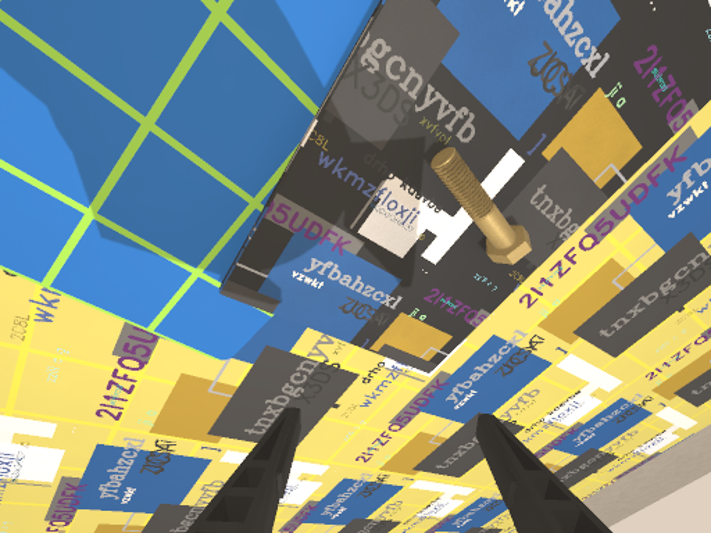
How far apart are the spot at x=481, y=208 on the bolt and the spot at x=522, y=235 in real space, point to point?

A straight line from the spot at x=481, y=208 on the bolt to the spot at x=522, y=235 would be 30 mm long.

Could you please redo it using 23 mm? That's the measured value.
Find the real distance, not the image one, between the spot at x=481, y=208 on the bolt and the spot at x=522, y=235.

The direct distance between the spot at x=481, y=208 on the bolt and the spot at x=522, y=235 works out to 23 mm.

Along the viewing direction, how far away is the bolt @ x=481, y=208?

The depth at the bolt @ x=481, y=208 is 104 mm.

